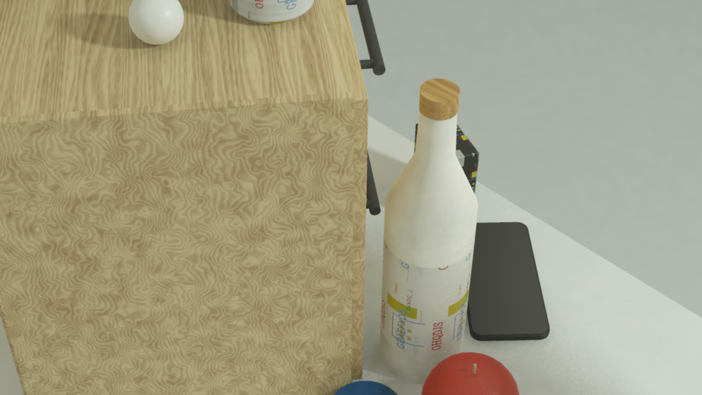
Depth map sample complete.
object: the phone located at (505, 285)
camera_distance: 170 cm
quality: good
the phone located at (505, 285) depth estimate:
170 cm
